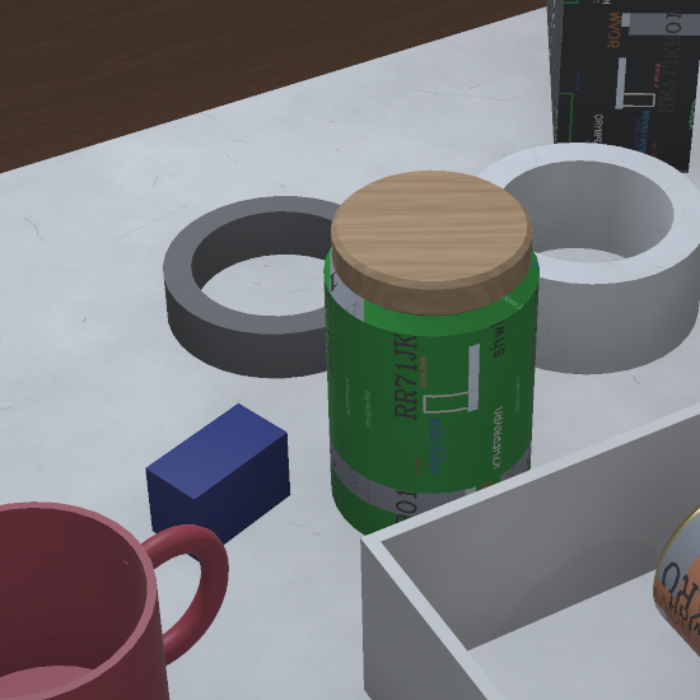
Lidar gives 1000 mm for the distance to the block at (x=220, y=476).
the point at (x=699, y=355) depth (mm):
1132
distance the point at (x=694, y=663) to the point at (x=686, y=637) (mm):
35
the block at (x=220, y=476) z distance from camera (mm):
1000
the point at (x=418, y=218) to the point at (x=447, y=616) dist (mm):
184
